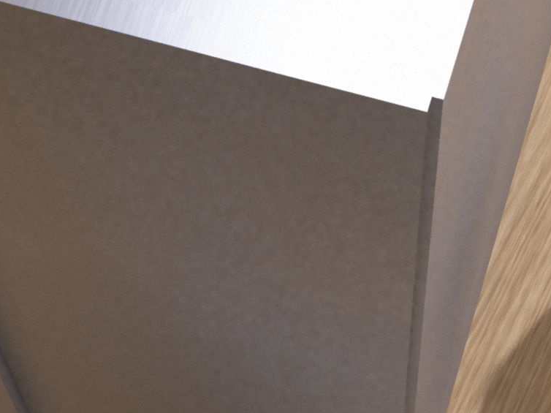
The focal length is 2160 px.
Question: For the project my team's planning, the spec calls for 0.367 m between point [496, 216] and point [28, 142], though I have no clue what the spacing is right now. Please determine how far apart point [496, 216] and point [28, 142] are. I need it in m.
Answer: 0.49

